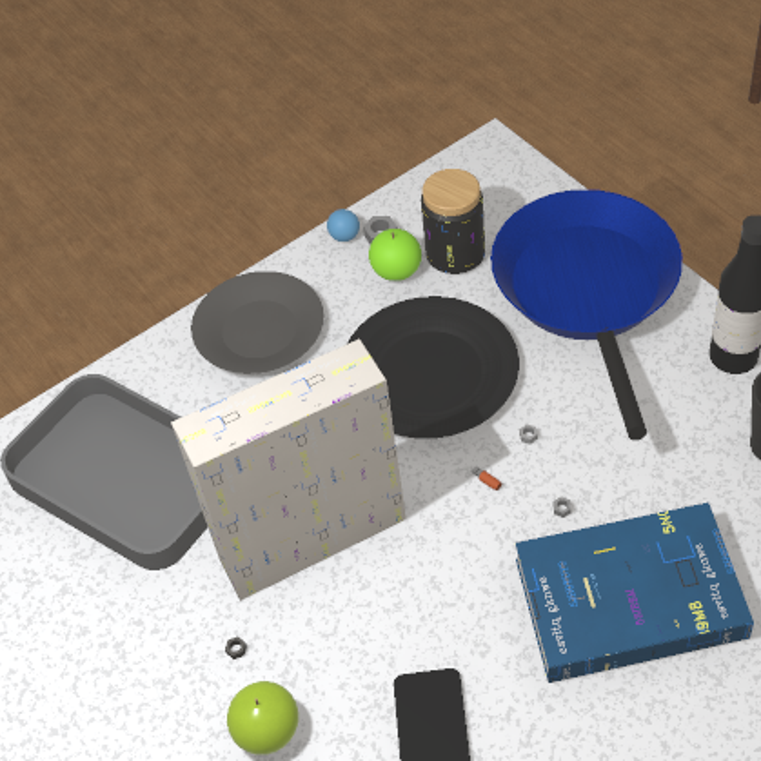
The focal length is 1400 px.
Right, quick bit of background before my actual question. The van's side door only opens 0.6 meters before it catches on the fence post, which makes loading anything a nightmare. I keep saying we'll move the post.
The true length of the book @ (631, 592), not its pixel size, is 0.2 meters.
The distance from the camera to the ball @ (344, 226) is 1.8 meters.
